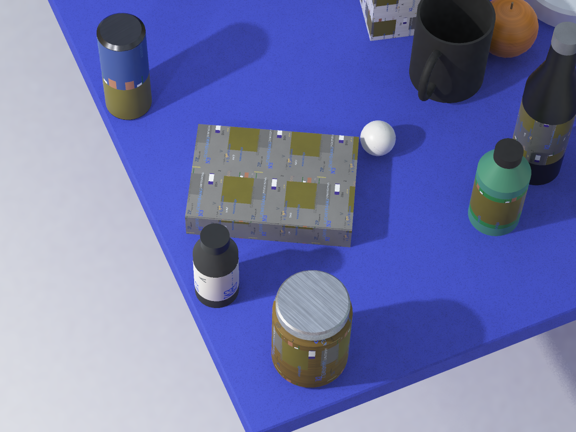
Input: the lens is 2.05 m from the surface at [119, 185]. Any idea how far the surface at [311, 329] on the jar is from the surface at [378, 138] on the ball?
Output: 0.25 m
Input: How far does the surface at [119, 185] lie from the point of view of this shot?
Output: 2.05 m
